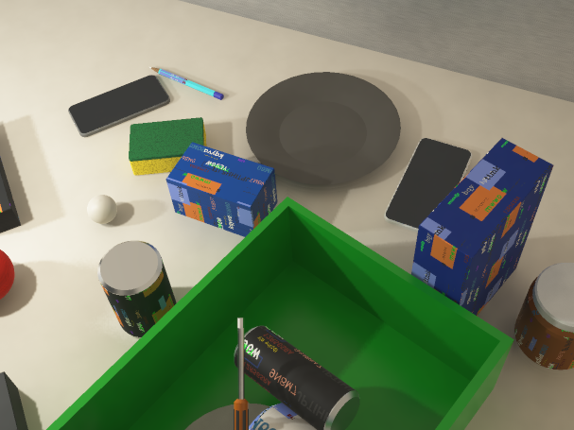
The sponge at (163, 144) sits 1051 mm from the camera.
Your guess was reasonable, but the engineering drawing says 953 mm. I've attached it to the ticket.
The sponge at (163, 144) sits 953 mm from the camera.
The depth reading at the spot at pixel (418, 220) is 894 mm.
